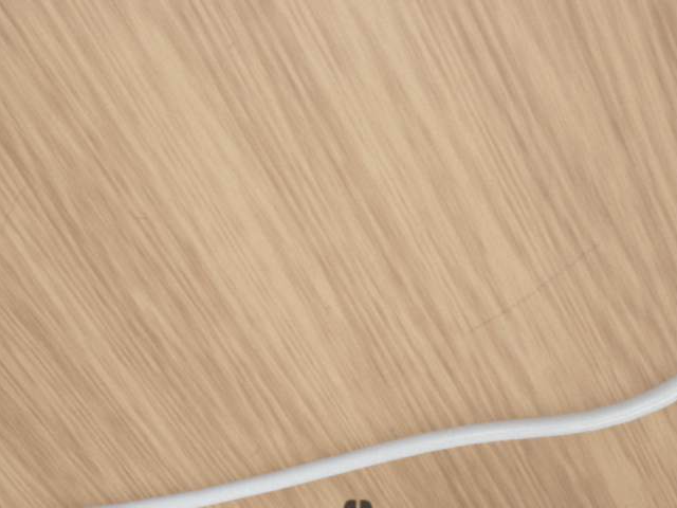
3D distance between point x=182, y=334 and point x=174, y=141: 2.5 inches
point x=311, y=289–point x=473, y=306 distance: 1.9 inches
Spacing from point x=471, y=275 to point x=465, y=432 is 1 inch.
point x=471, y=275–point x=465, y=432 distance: 1 inch
